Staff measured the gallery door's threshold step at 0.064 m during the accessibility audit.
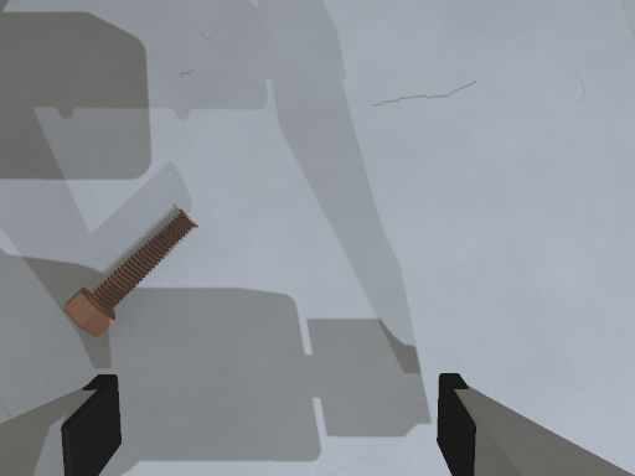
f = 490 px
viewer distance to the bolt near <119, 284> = 0.141 m
